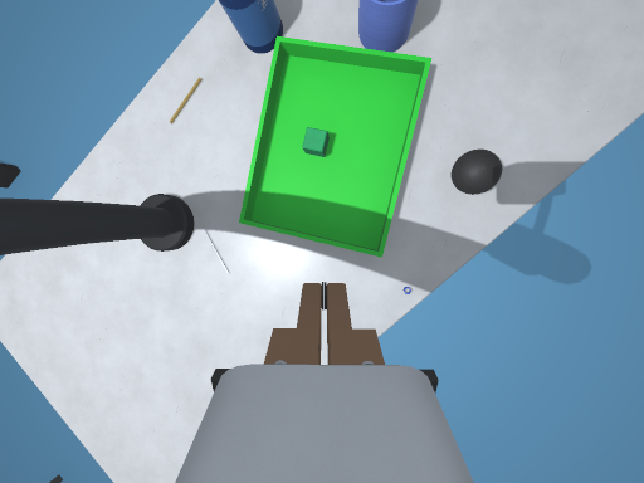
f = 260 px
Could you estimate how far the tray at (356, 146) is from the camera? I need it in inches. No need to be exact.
Maybe 15 in.

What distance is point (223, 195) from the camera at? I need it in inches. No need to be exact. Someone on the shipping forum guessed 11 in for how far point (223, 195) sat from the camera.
Close to 16 in.

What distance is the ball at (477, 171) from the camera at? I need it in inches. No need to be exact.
That's 12 in.

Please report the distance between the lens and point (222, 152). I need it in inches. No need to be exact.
The depth is 16 in.

